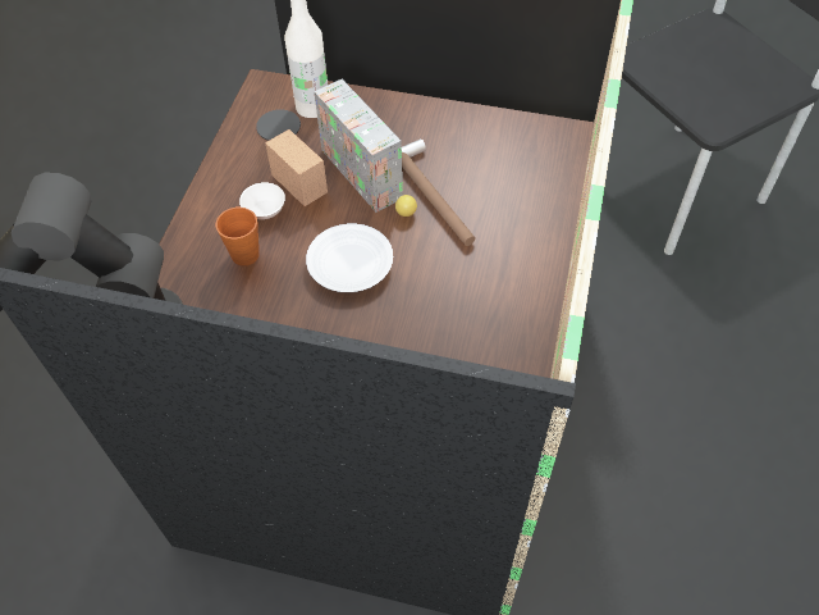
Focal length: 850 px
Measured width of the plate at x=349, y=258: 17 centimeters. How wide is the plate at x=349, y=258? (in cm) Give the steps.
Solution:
Physical size = 17.0 cm, as given
No estimate is needed, so the answer is 17.0 cm.
